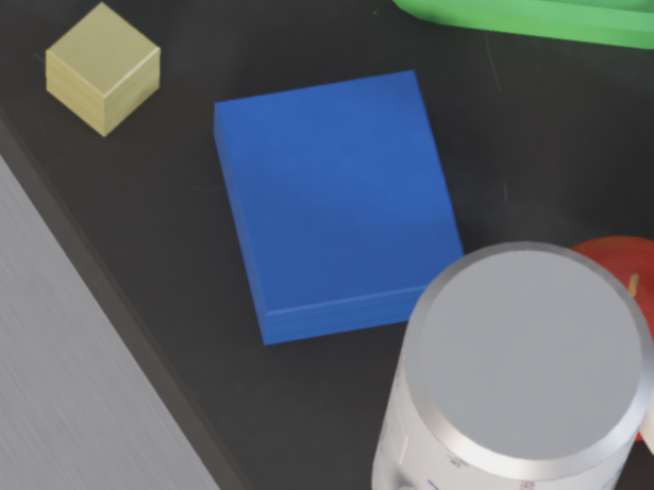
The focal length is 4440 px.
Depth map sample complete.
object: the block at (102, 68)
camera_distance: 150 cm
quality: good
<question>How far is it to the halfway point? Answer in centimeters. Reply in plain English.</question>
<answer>That would be 75 cm.</answer>
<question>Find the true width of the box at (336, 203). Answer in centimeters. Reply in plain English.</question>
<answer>The width of the box at (336, 203) is 7.2 cm.</answer>
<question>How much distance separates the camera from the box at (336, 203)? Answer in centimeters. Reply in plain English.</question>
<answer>Seen from the camera, the box at (336, 203) lies at a depth of 147.7 cm.</answer>
